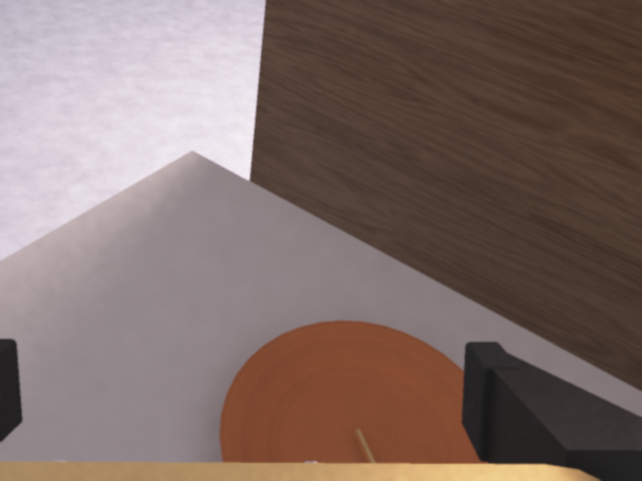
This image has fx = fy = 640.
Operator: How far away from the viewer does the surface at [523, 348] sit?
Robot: It's roughly 54 cm from the lens.
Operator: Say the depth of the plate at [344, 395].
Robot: It's 47.2 cm away.
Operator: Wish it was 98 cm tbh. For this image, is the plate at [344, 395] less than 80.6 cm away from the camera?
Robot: yes
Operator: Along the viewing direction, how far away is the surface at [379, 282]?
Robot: About 57.5 cm from the camera.
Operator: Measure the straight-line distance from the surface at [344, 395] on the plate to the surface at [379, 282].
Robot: ~13.3 cm
